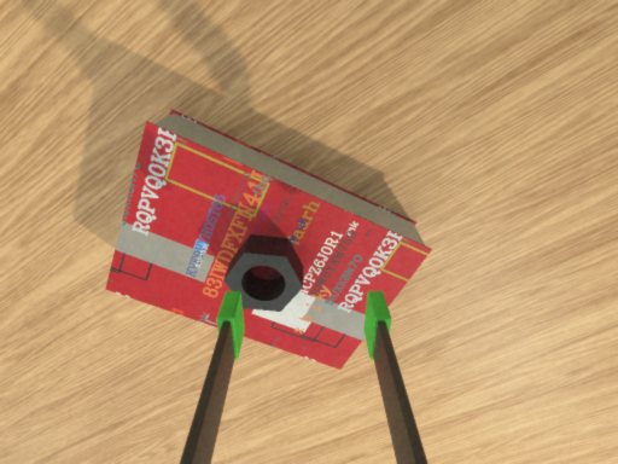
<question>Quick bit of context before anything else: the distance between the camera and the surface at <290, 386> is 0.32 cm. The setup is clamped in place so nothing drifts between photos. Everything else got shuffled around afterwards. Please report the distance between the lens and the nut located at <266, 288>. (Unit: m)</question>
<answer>I'd estimate 0.21 m.</answer>
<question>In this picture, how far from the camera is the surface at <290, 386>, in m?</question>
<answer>Roughly 0.32 m. The 0.32 cm figure must have the wrong number or unit.</answer>
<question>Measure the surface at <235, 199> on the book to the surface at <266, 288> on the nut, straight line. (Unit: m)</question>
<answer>~0.057 m</answer>
